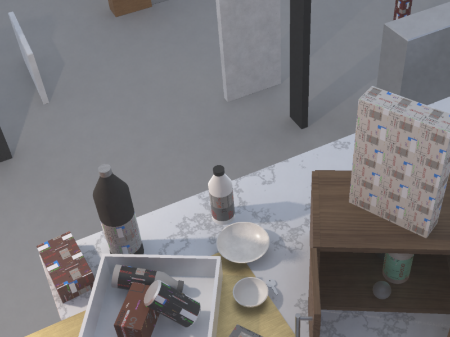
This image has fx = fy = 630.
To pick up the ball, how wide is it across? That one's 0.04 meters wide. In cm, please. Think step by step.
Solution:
Real size ≈ 4.0 cm (given)
No estimate is needed, so the answer is 4.0 cm.
